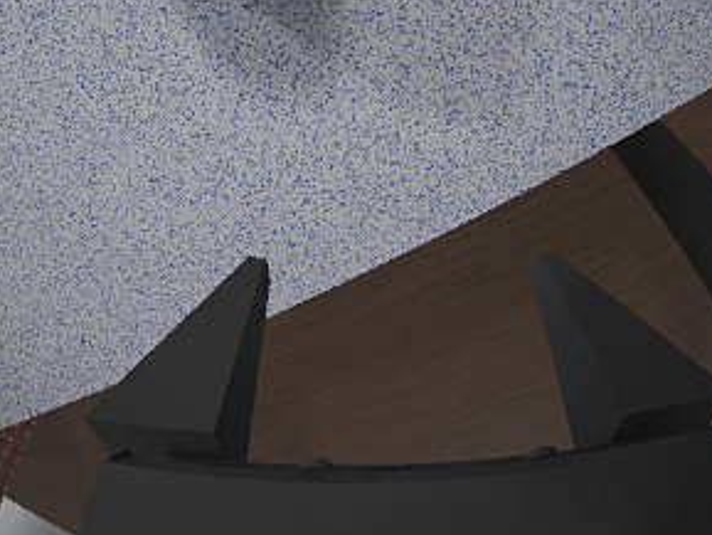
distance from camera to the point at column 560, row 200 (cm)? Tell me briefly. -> I'd estimate 128 cm.
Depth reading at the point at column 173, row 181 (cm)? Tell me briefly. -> 24.2 cm, roughly.
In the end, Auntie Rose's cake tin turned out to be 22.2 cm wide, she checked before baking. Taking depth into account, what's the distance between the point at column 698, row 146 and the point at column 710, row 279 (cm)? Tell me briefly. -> My estimate is 93.8 cm.
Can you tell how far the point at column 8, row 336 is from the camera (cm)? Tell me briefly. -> I'd say 34.3 cm.
